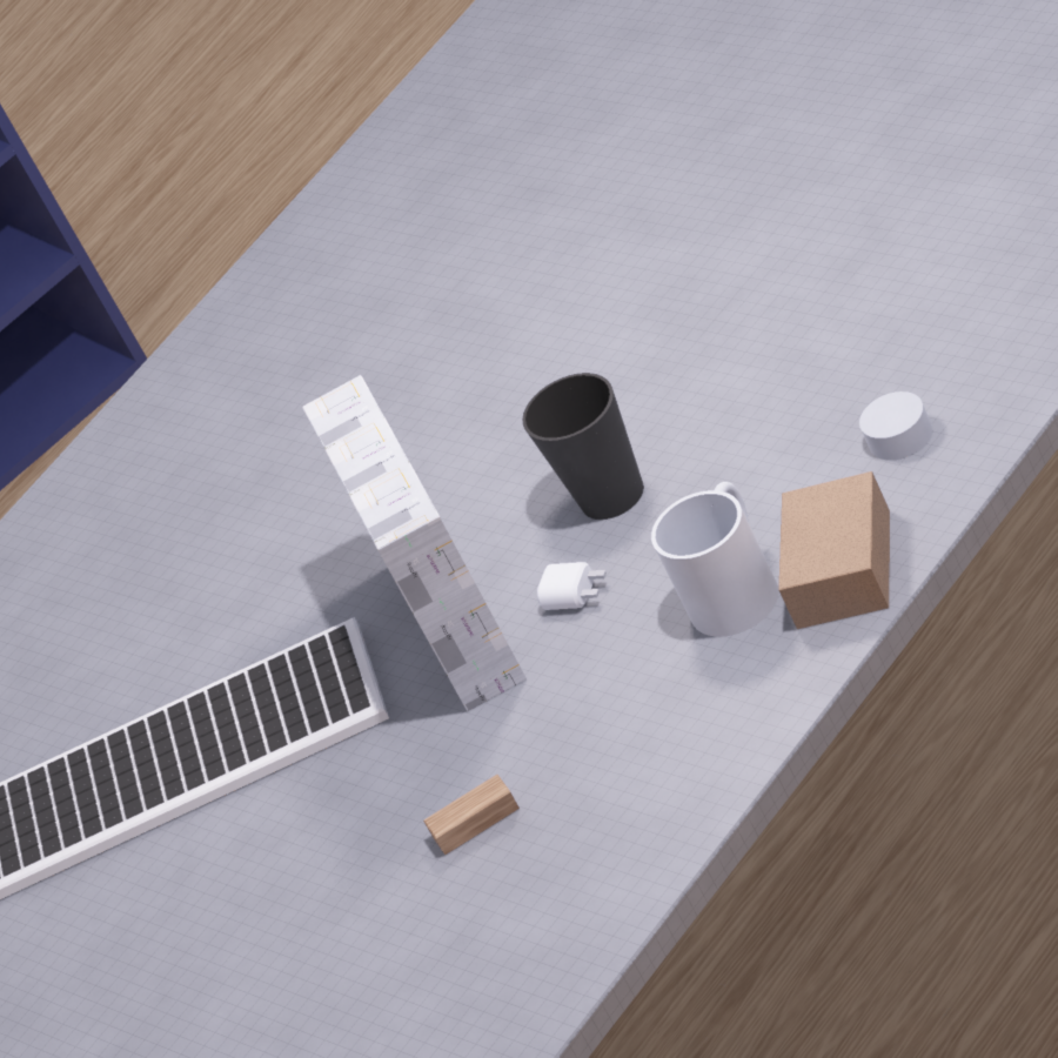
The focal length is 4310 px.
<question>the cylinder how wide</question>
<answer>The width of the cylinder is 5 cm.</answer>
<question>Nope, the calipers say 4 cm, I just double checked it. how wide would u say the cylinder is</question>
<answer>The cylinder measures 4 cm across.</answer>
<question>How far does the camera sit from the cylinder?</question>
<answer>Relative to the camera, the cylinder sits at a depth of 264 cm.</answer>
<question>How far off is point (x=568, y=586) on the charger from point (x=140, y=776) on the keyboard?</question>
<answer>In the real scene, point (x=140, y=776) on the keyboard and point (x=568, y=586) on the charger are separated by 29 cm, point to point.</answer>
